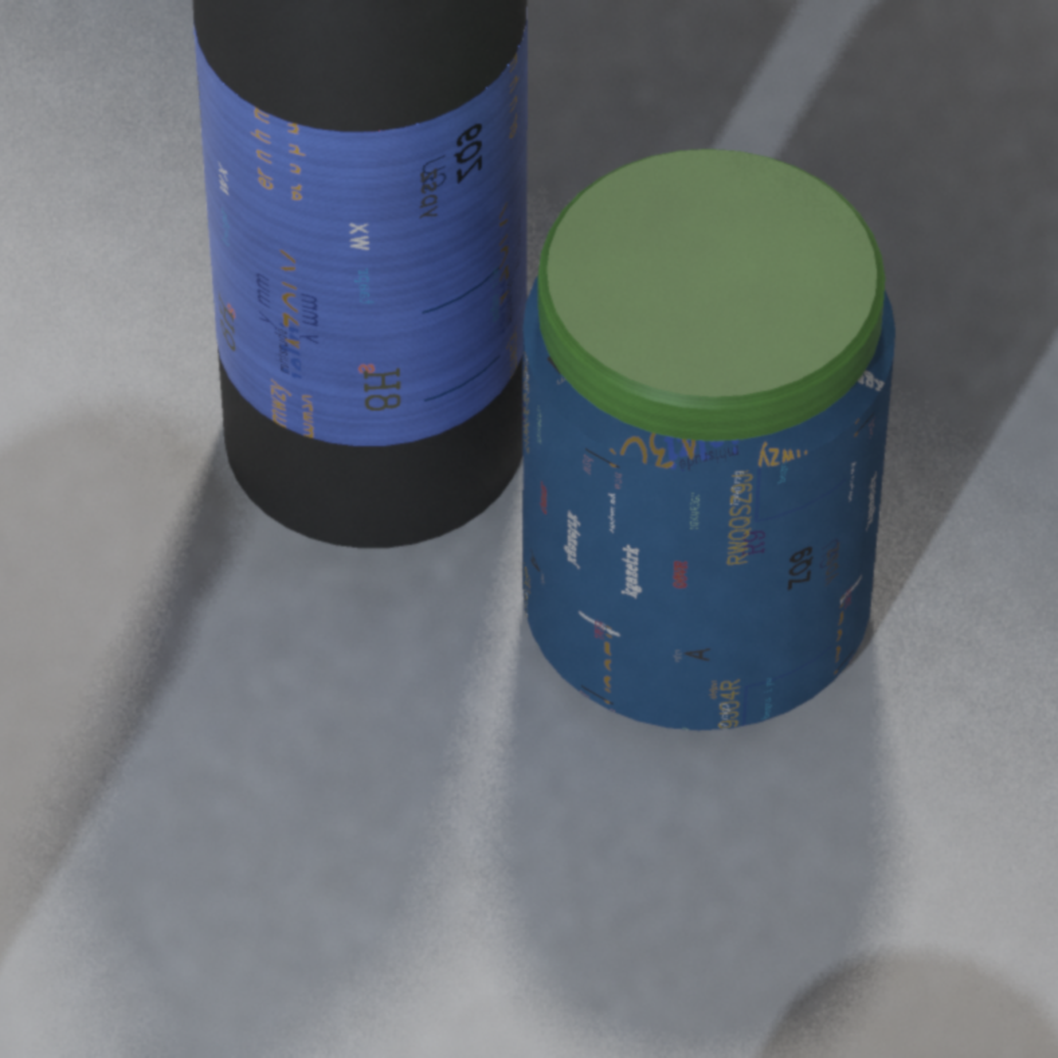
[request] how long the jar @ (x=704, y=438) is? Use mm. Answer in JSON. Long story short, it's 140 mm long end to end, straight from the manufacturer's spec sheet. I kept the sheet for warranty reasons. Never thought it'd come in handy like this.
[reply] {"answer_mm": 140}
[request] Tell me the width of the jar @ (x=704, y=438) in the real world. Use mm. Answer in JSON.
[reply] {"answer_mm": 83}
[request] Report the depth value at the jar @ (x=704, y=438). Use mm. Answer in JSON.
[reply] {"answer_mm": 1099}
